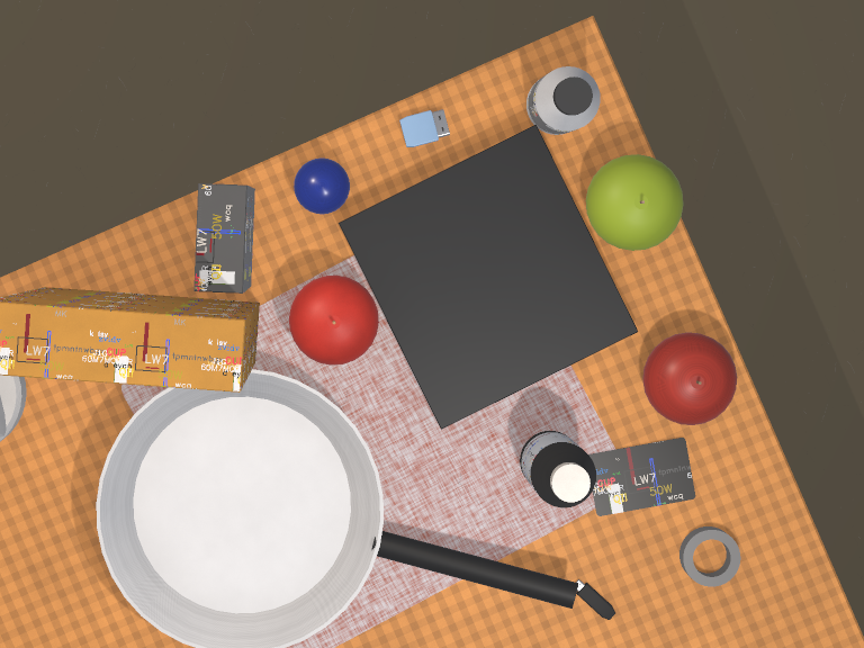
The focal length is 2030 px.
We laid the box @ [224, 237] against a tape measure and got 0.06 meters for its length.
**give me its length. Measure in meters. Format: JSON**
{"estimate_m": 0.06}

